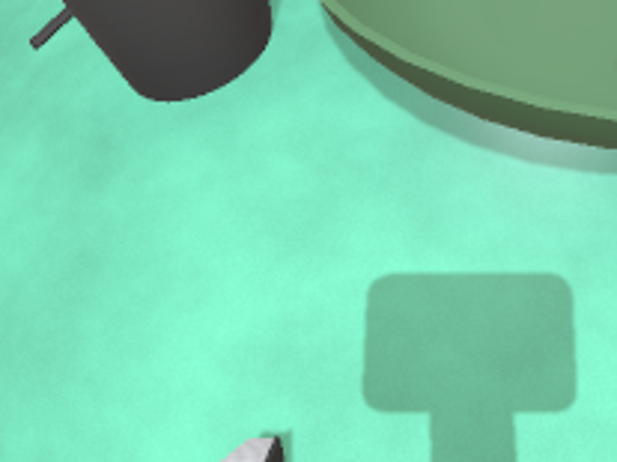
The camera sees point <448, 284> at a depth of 6.6 inches.
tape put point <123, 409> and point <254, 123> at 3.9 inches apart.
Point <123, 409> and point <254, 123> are 3.9 inches apart.
